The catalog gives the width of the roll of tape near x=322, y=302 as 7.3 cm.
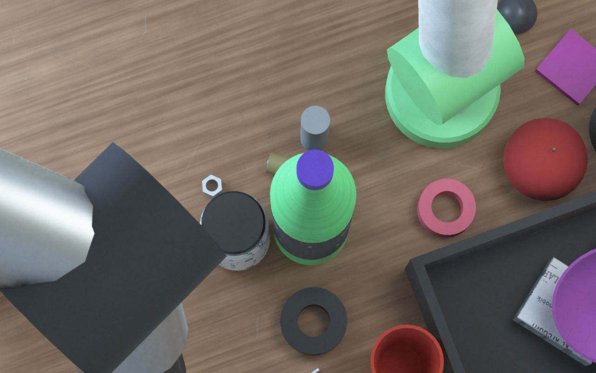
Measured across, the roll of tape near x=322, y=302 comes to 7.3 cm.
